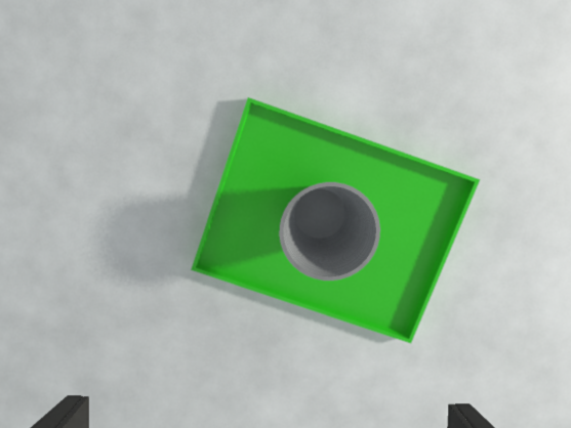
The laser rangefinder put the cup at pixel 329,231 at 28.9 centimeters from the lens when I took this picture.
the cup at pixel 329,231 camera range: 28.9 centimeters
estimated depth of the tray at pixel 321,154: 28.3 centimeters
